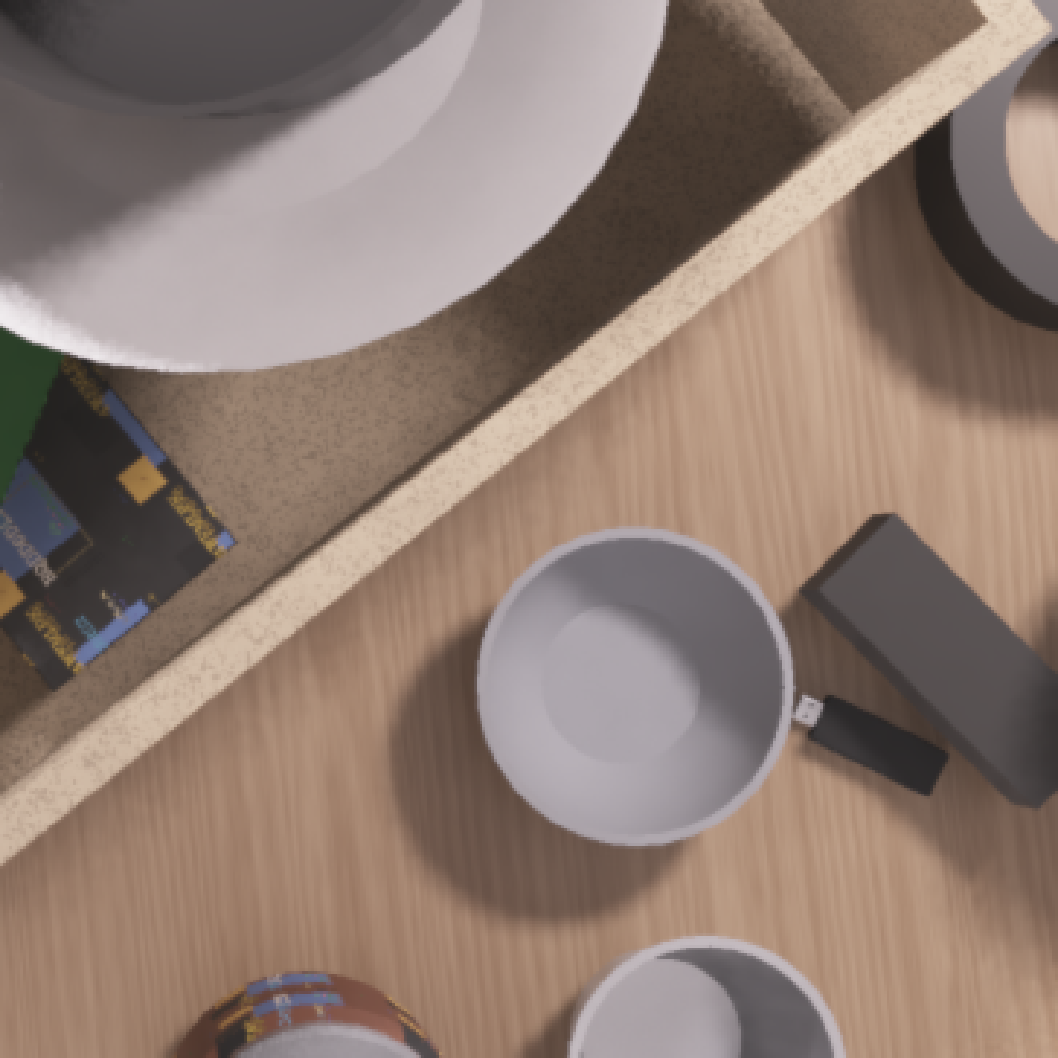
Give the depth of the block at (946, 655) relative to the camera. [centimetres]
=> 99.6 centimeters.
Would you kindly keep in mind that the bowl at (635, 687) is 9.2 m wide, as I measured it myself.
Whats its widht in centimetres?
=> 9.2 m can't be right. It looks like about 9.2 centimeters.
